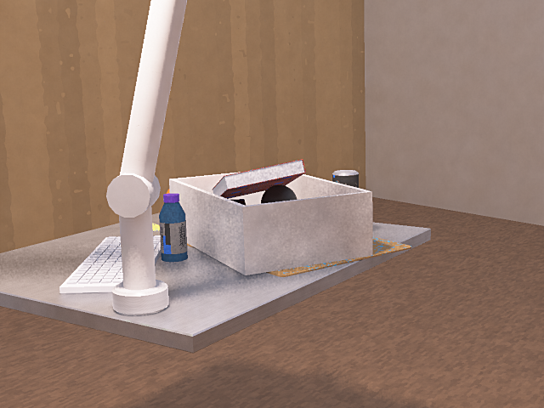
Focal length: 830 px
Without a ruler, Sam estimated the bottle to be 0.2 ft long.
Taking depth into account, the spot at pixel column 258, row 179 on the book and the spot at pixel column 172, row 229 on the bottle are 0.6 ft apart.
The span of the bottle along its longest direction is 0.4 ft.
